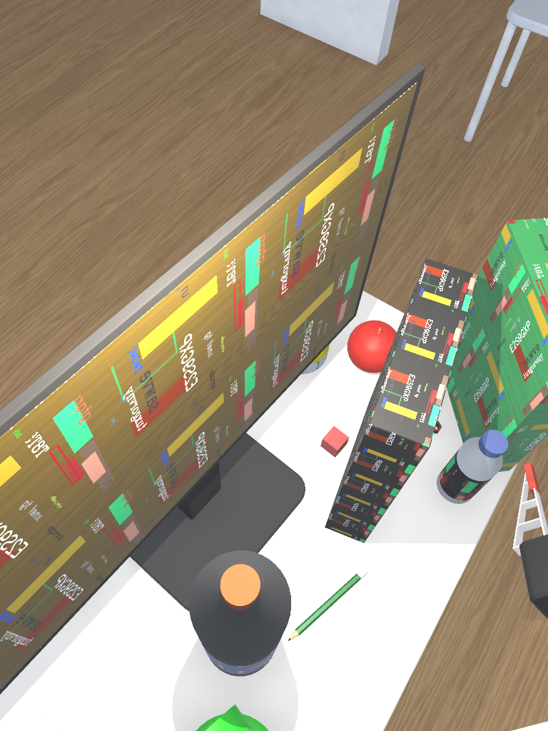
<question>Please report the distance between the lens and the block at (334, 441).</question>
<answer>The camera is separated from the block at (334, 441) by 82.7 centimetres.</answer>
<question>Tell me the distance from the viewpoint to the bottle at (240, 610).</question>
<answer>The depth of the bottle at (240, 610) is 46.6 centimetres.</answer>
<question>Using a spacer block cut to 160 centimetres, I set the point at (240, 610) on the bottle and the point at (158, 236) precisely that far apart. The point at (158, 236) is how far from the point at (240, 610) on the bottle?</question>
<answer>Measured point to point, the point at (240, 610) on the bottle and the point at (158, 236) are 160 centimetres apart.</answer>
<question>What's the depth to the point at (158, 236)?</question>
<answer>The range from the camera to the point at (158, 236) is 191.2 centimetres.</answer>
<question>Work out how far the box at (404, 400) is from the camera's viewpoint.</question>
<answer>Seen from the camera, the box at (404, 400) lies at a depth of 52.9 centimetres.</answer>
